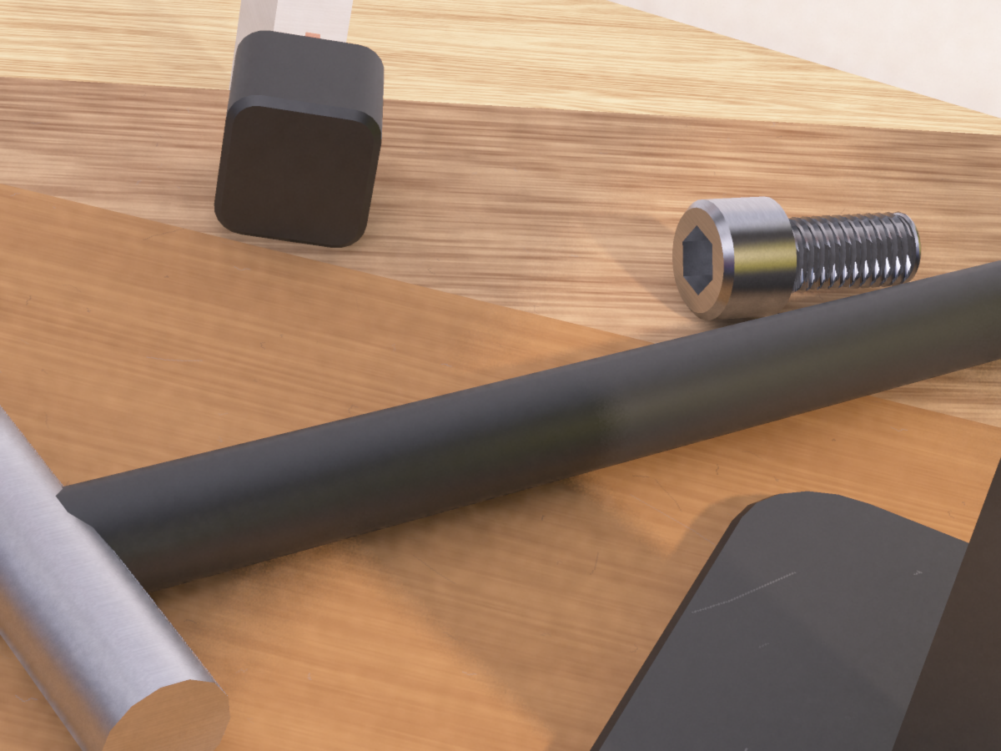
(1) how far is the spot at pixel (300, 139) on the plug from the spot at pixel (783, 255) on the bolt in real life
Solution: Estimated: 12.5cm.
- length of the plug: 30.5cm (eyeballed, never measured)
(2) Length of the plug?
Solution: My estimate is 5.5cm.
